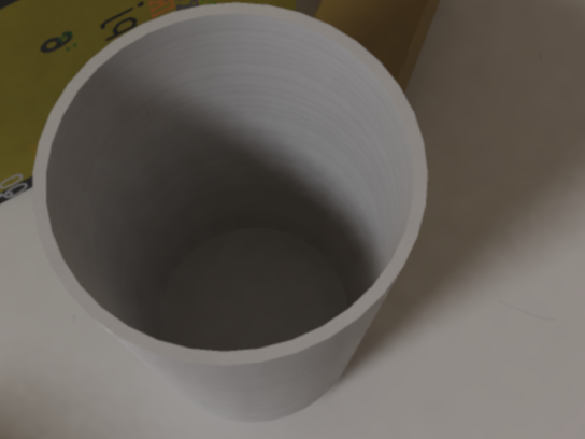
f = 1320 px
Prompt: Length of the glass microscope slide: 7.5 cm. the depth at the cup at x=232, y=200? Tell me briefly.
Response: I'd say 39.3 cm.

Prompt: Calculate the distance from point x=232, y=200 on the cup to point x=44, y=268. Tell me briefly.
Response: Around 6.4 cm, point to point.

